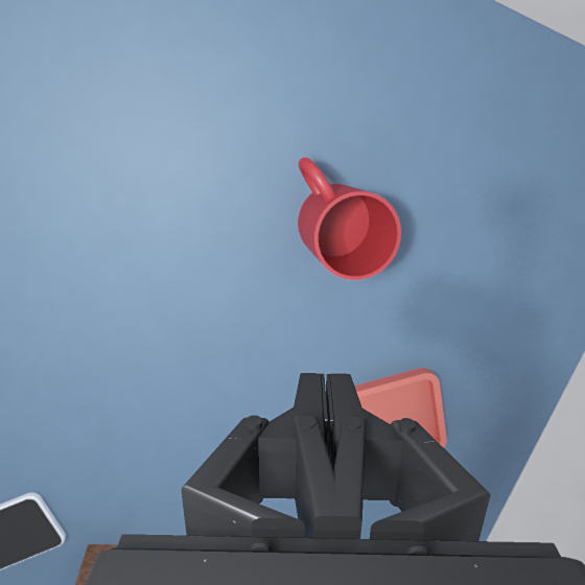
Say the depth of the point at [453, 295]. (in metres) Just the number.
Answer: 0.51
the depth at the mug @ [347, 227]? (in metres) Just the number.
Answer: 0.467
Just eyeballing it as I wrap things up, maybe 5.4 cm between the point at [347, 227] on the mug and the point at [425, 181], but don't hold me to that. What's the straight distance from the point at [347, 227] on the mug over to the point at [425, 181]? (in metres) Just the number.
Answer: 0.089
